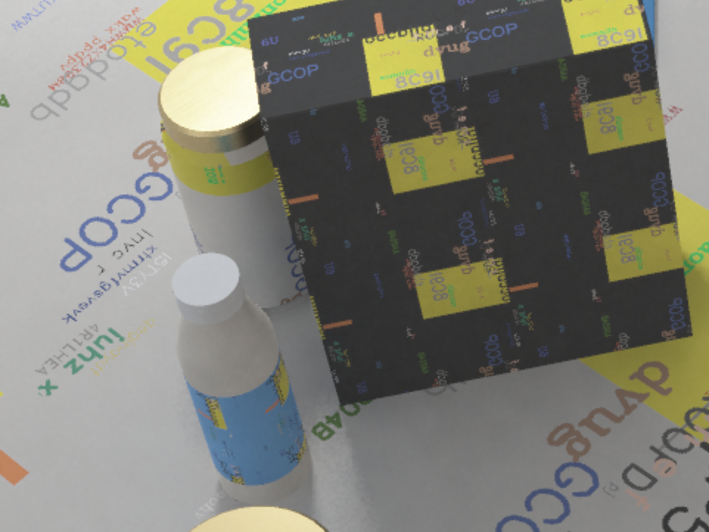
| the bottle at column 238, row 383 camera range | 1.33 m |
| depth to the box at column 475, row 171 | 1.32 m |
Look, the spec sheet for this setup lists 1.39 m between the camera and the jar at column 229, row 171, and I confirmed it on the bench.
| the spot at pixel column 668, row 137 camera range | 1.5 m |
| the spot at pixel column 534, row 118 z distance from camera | 1.29 m |
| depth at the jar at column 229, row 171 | 1.39 m |
